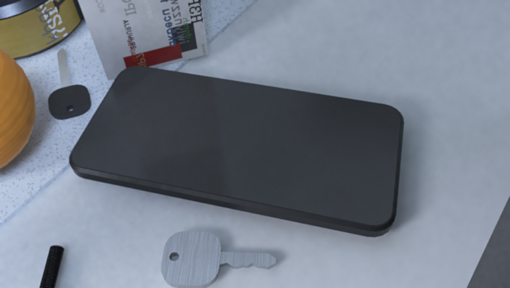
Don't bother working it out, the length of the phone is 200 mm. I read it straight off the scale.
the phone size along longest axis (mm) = 200
